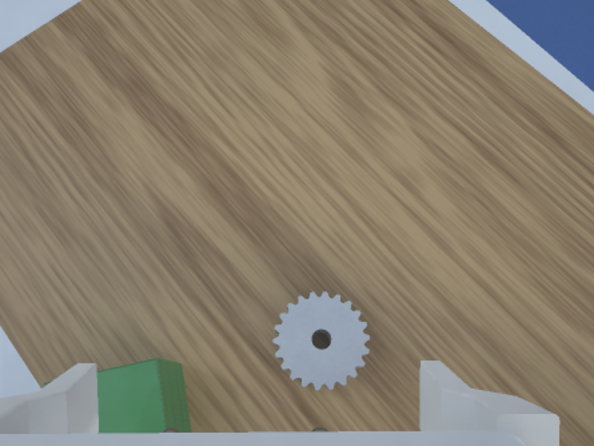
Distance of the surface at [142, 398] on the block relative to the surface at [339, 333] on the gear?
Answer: 3.5 in
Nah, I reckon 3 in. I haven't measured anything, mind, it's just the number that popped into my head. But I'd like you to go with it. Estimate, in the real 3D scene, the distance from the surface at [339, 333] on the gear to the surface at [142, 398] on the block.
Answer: 3.5 in
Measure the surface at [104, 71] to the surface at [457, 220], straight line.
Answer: 8.6 in
